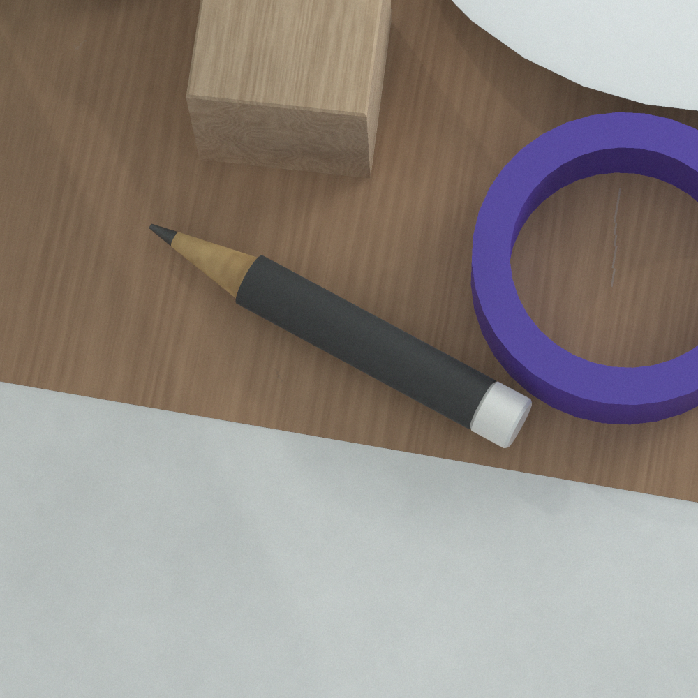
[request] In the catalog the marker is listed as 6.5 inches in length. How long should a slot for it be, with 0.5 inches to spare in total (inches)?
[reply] 7 inches
